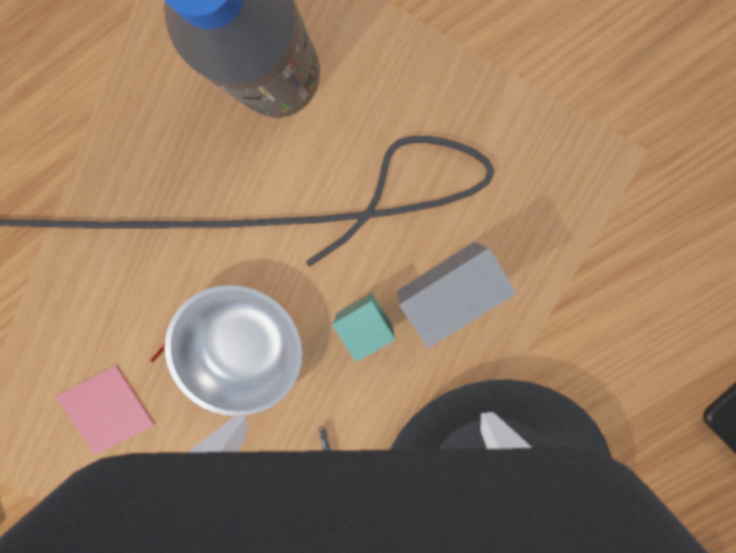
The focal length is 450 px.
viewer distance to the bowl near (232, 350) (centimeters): 32.1
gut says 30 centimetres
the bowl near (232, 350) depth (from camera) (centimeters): 32.1
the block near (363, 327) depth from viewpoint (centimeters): 28.9
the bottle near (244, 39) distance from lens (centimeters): 18.9
